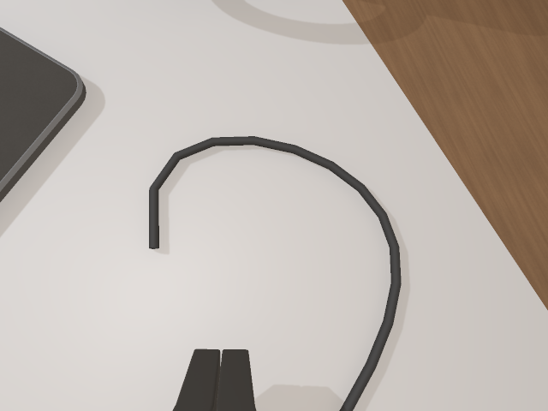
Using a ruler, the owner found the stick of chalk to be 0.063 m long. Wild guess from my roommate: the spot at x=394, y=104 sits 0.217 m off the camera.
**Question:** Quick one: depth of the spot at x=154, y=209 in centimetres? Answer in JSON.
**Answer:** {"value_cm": 16.9}

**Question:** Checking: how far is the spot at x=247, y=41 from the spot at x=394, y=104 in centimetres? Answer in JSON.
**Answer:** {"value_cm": 7.8}

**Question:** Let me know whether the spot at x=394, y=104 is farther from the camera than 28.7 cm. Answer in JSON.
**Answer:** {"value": false}

